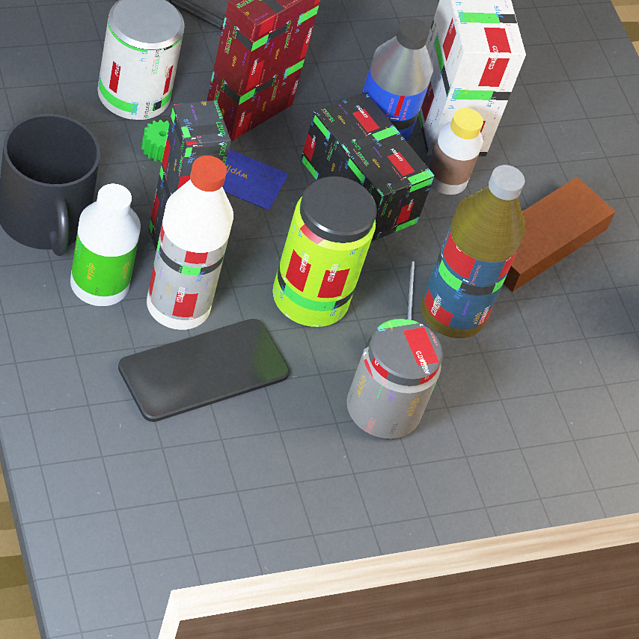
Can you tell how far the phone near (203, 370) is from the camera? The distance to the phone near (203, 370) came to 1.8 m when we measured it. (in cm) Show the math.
Distance = 180.0 cm (given)
There's nothing to calculate: the depth is 180.0 cm.
